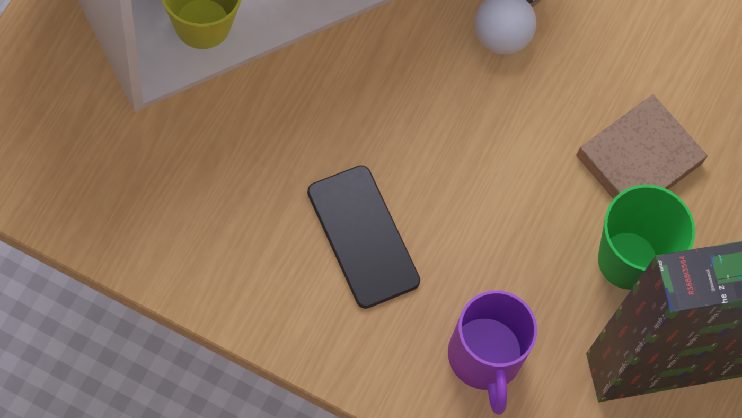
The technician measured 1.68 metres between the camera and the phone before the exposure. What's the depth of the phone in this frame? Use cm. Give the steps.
Distance from the camera ≈ 168.0 cm, as given
There's nothing to calculate: the depth is 168.0 cm.
